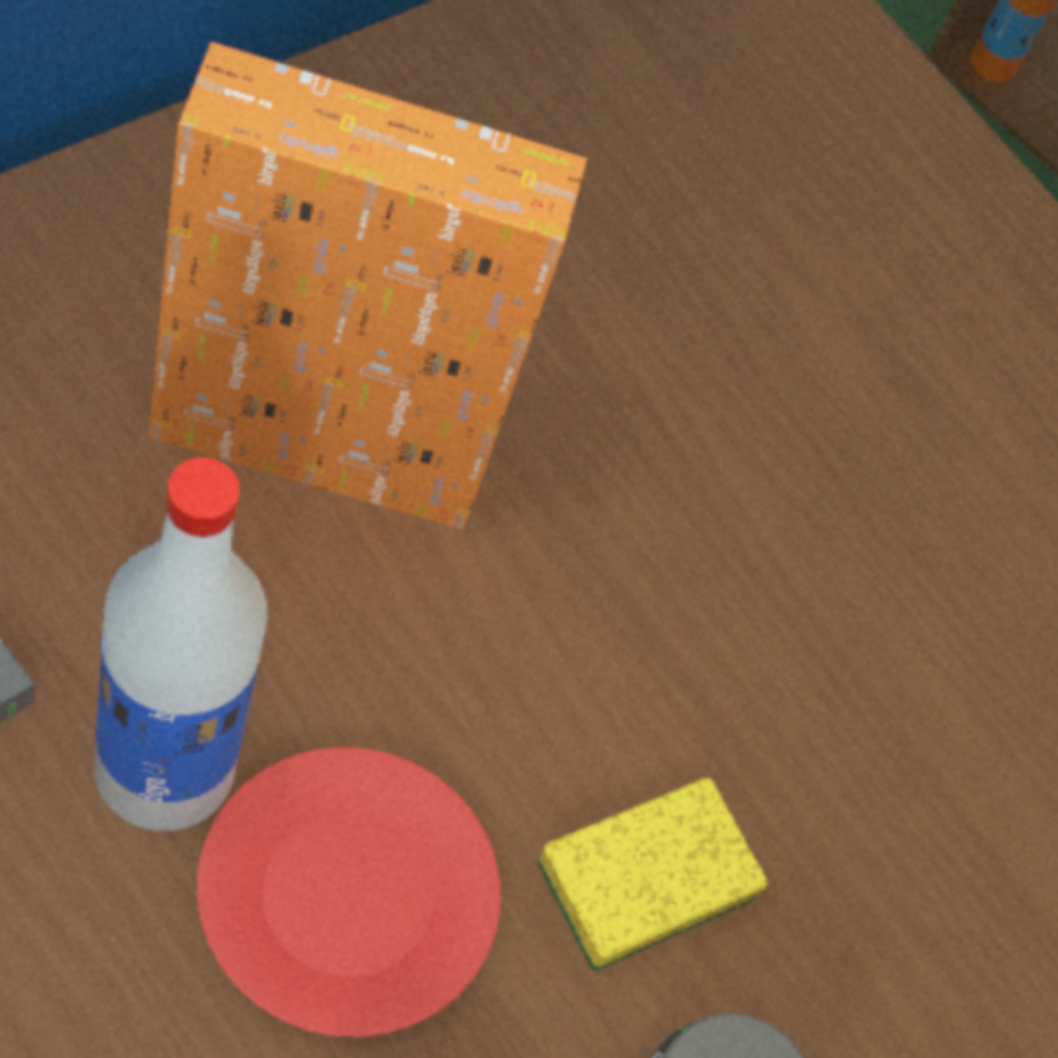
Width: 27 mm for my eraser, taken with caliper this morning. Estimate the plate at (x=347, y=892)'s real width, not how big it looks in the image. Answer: about 160 mm
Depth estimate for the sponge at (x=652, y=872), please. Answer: about 1207 mm
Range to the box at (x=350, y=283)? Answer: about 1134 mm
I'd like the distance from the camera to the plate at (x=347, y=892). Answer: about 1185 mm
